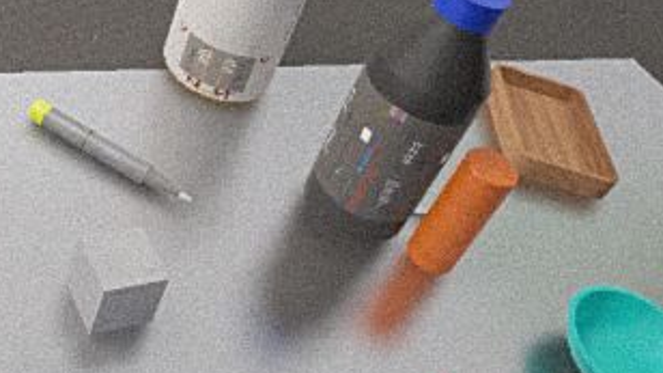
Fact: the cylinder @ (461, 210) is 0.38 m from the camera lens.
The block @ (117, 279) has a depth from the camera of 0.29 m.
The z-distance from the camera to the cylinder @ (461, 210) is 0.38 m.
